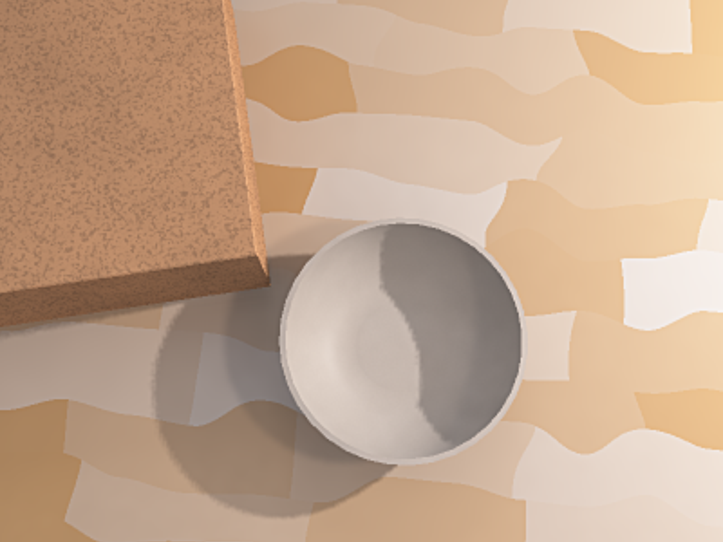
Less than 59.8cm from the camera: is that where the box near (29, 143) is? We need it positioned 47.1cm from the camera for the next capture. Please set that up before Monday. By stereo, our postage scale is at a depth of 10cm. yes
